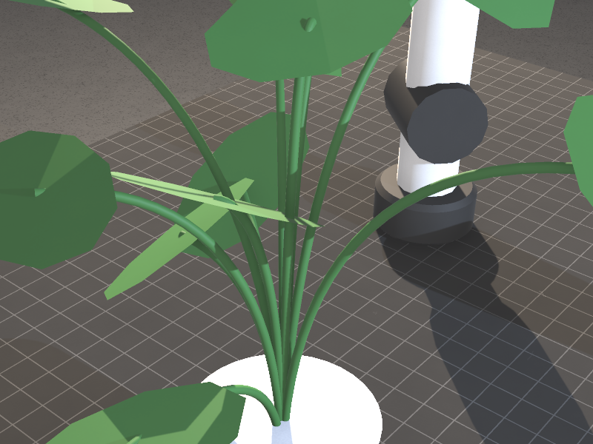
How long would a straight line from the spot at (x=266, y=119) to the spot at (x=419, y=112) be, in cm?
About 18.8 cm, straight-line.

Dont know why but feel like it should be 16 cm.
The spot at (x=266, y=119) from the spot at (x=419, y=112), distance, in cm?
About 18.8 cm.

